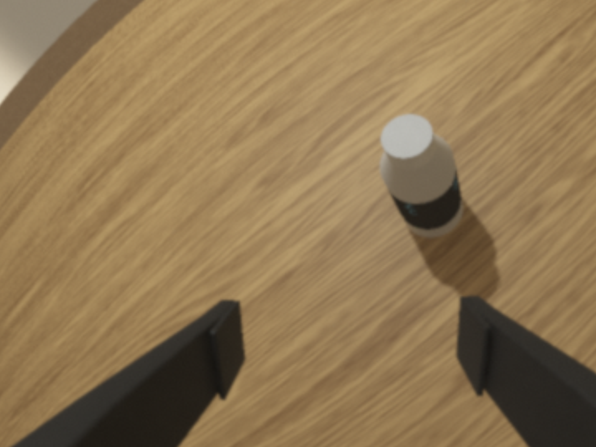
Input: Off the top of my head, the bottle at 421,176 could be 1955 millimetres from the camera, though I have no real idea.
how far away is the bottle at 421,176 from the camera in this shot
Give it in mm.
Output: 237 millimetres.
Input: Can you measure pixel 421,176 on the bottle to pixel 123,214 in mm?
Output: 355 millimetres.
